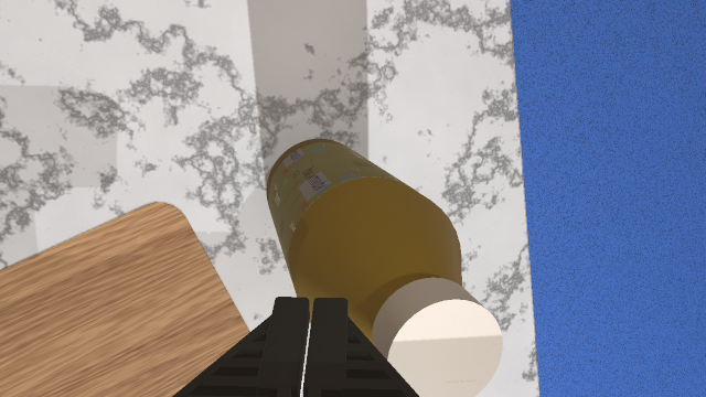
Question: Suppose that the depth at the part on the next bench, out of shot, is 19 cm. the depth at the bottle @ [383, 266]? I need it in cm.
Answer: Approximately 13.8 cm

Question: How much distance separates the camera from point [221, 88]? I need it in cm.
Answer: Approximately 25.7 cm

